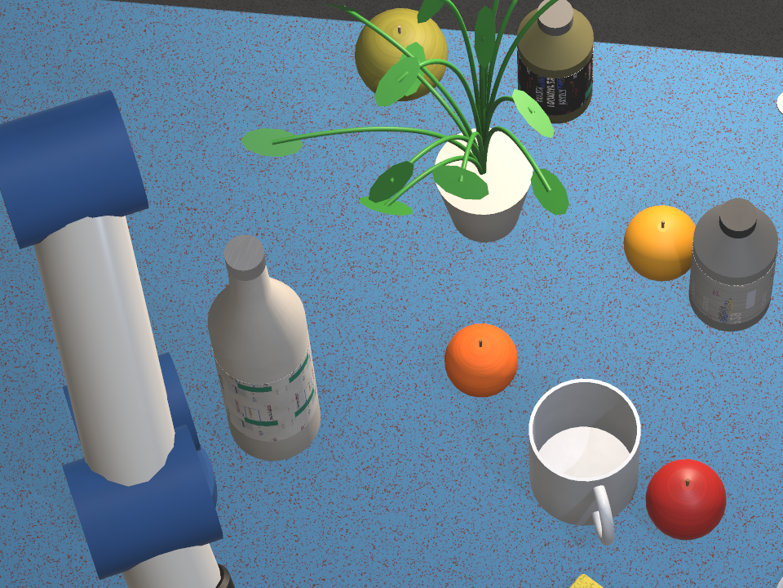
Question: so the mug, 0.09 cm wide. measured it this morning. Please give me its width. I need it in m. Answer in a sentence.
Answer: I think there's been a mix-up: it looks like 0.09 metres, not 0.09 cm.

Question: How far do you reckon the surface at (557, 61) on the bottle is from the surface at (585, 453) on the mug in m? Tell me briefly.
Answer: Roughly 0.33 metres in a straight line.

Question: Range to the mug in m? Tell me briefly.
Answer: Close to 2.69 metres.

